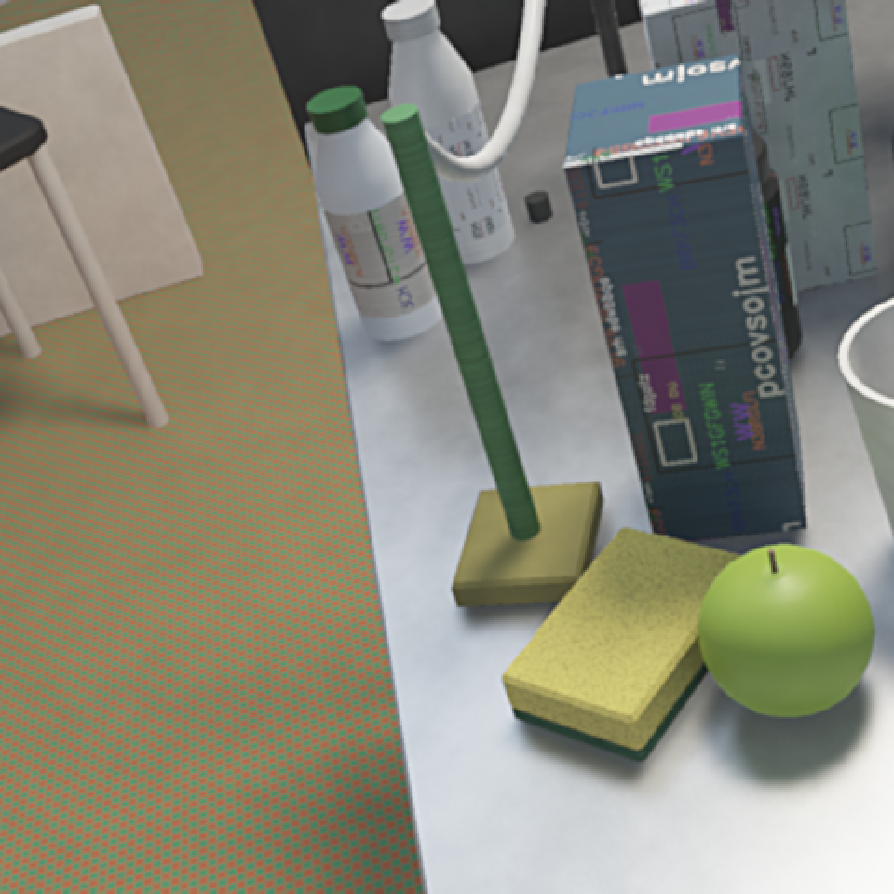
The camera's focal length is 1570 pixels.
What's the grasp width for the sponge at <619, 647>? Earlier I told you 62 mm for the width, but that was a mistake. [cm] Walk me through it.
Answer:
Depth ≈ 63.2 cm
Edge pixels: (568, 594), (697, 685)
Apparent size = √((697 - 568)² + (685 - 594)²) = 158 px
True size = depth × apparent size / focal length = 63.2 × 158 / 1570 = 6.4 cm
